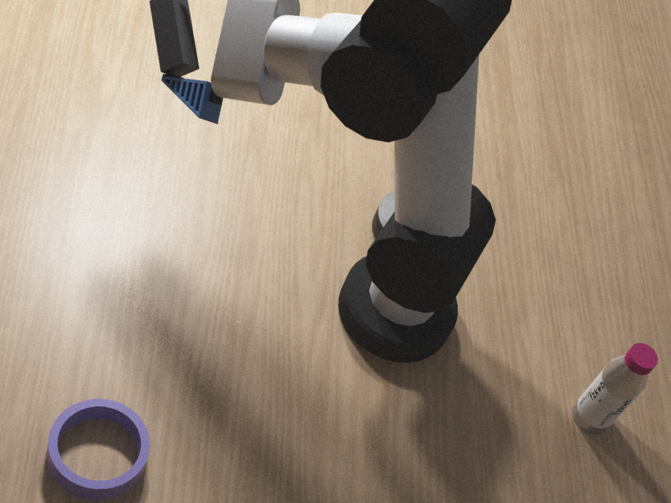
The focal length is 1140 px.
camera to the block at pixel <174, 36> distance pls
about 1116 millimetres

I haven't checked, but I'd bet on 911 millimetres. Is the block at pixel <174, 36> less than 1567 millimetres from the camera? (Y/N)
Y

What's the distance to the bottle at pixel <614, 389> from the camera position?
about 1164 millimetres

